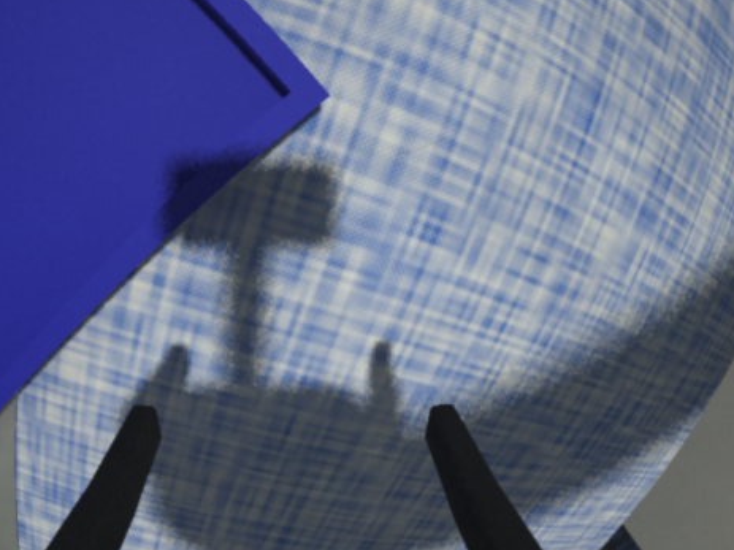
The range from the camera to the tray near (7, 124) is 0.121 m.
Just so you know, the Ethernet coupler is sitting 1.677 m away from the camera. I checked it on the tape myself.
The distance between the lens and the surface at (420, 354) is 0.189 m.
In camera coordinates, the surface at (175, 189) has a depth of 0.143 m.
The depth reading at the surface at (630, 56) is 0.165 m.
